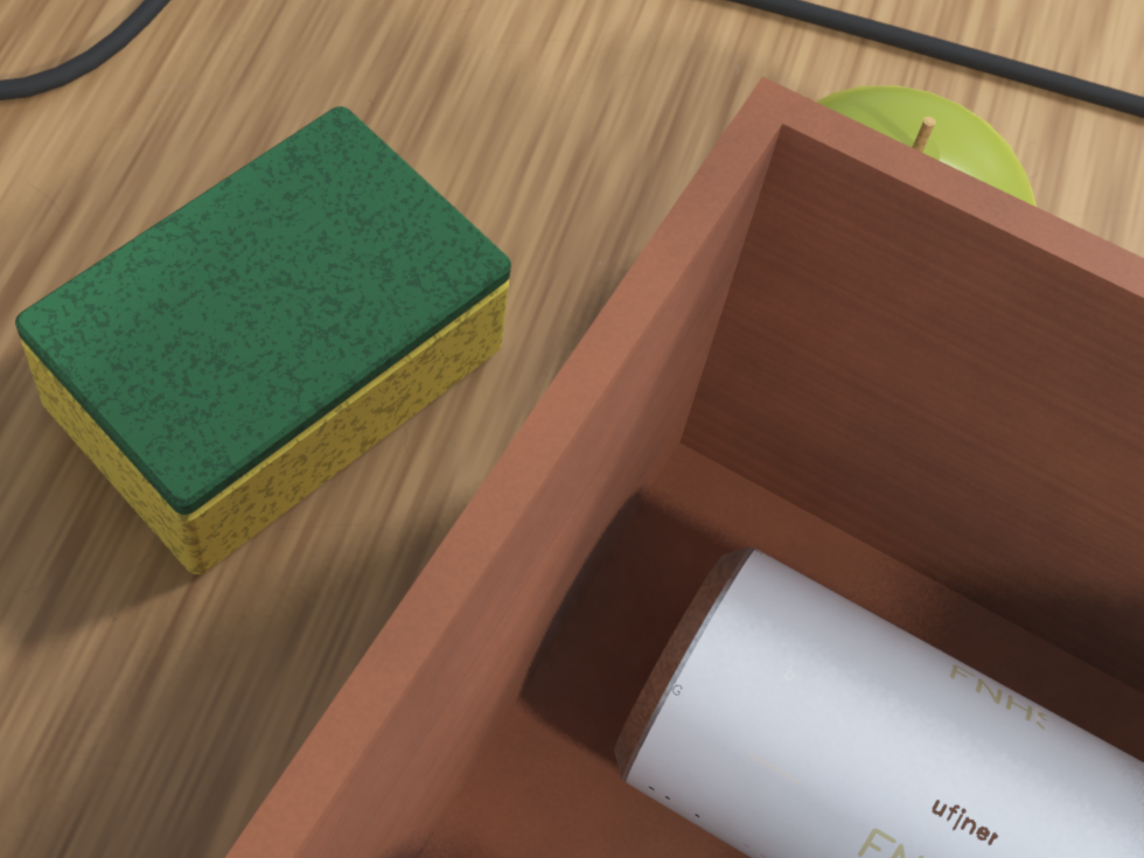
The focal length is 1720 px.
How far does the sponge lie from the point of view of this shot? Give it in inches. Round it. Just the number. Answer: 15
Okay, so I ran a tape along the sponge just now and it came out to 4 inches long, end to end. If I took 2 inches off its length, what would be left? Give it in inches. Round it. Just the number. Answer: 2
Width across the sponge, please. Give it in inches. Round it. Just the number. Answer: 3
